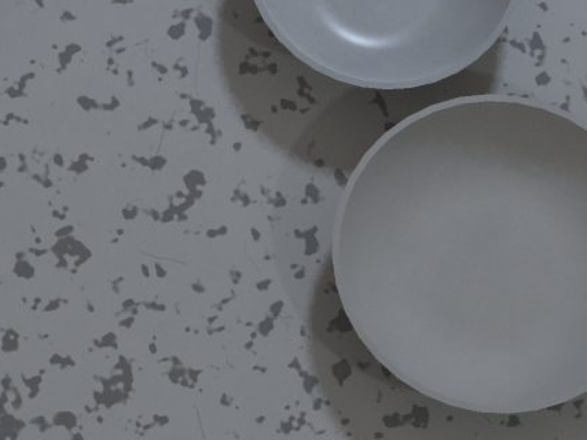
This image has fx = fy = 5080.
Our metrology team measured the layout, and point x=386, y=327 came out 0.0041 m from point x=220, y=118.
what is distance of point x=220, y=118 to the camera 2.1 m.
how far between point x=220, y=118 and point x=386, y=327 About 0.1 m, going by the photo. Is 0.0041 m a typo?
